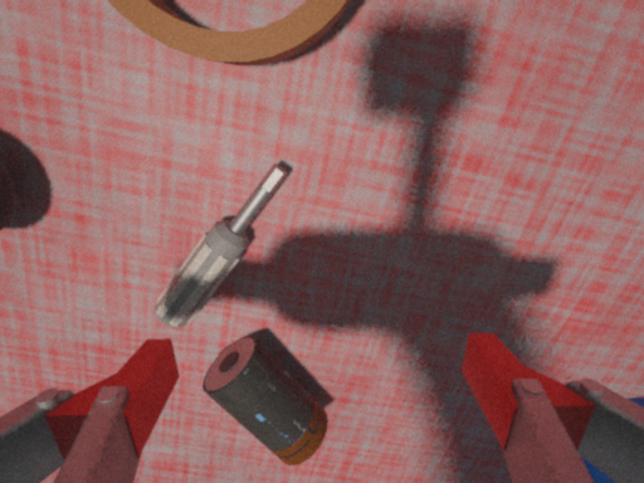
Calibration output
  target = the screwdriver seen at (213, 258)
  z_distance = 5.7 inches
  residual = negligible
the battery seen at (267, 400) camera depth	6.3 inches
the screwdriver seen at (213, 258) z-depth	5.7 inches
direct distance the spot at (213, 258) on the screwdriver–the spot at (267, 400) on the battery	2.8 inches
